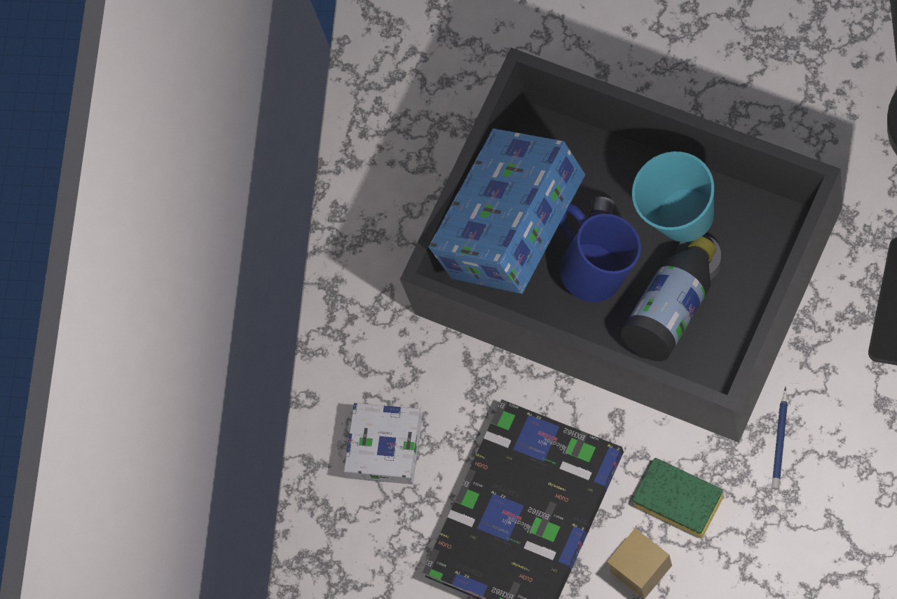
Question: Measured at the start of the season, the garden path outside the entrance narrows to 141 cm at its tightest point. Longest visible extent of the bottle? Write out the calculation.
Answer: Distance: about 341.2 cm
Opposite edges: (638, 354), (707, 239)
Size in the image = sqrt((707 - 638)^2 + (354 - 239)^2) = 134 px
Focal length: about 3070 px
Physical size = distance * size in the image / focal length = 341.2 * 134 / 3070 = 14.9 cm
